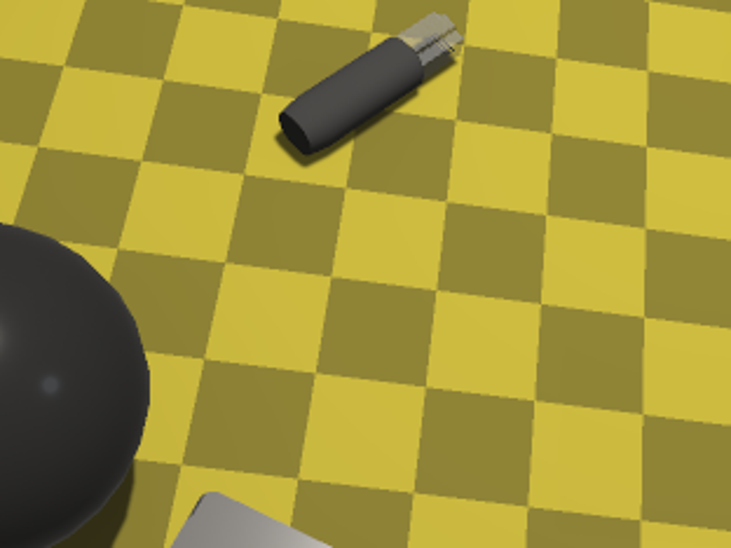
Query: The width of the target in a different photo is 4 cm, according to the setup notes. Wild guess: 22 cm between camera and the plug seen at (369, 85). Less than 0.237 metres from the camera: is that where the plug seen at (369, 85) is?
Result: no
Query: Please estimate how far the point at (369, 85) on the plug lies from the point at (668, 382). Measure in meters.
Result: 0.105 metres
